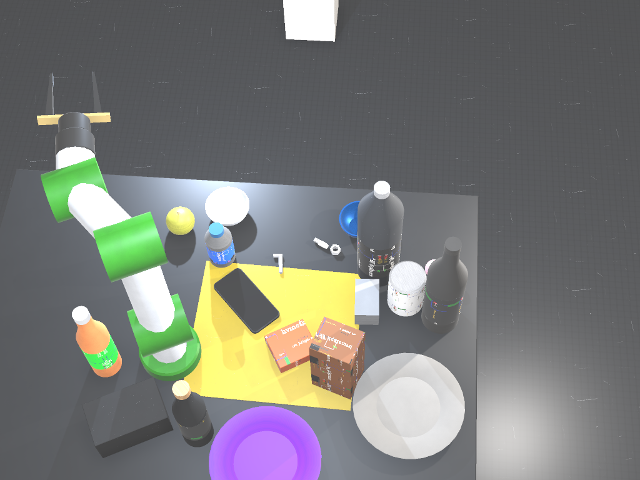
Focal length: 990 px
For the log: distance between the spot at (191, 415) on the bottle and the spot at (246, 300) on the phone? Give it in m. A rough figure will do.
0.3 m

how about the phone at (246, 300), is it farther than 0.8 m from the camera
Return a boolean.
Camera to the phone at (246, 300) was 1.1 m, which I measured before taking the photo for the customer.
True

